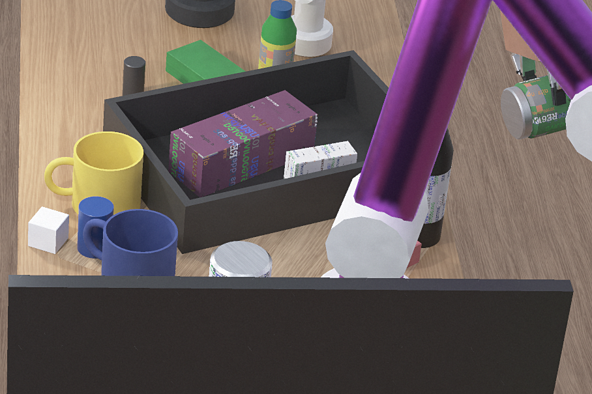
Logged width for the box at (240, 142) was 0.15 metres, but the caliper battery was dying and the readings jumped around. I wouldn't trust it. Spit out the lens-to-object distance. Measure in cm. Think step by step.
Actual span: about 9.5 cm
Edges: (230, 110), (255, 176)
Span in the image = sqrt((255 - 230)^2 + (176 - 110)^2) = 71 px
Focal length: about 2230 px
Distance from the camera = focal length * actual span / span in the image = 2230 * 9.5 / 71 = 298.4 cm
